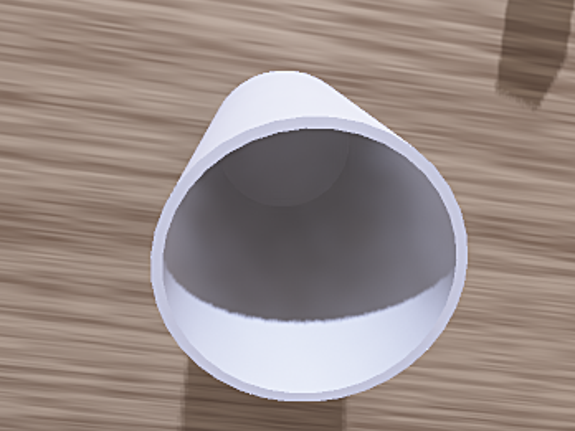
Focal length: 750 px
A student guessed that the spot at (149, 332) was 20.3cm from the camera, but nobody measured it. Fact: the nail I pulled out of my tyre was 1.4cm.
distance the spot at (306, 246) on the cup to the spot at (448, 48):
9.5cm
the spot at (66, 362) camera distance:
33.5cm
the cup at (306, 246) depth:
28cm
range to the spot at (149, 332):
33.2cm
